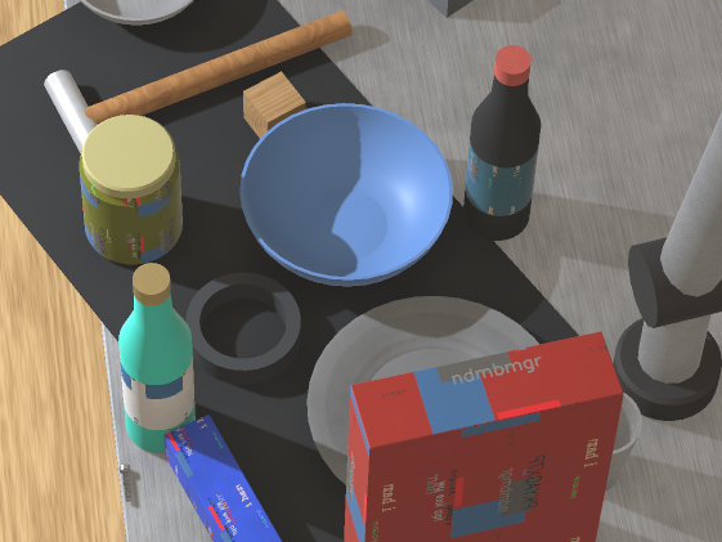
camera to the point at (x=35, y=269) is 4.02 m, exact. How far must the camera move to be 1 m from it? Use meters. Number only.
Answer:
3.02
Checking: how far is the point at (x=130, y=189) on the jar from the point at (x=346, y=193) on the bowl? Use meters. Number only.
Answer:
0.25
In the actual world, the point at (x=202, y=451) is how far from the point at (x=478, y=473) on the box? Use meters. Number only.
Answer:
0.33
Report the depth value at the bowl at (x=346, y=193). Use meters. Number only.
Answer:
2.98
